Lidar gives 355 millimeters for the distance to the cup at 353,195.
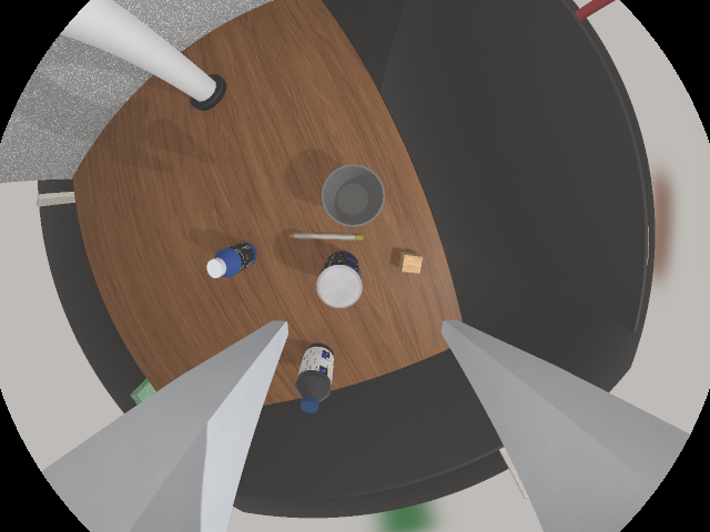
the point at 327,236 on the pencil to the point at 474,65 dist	510 millimeters
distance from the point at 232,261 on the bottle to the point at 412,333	331 millimeters
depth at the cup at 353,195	355 millimeters
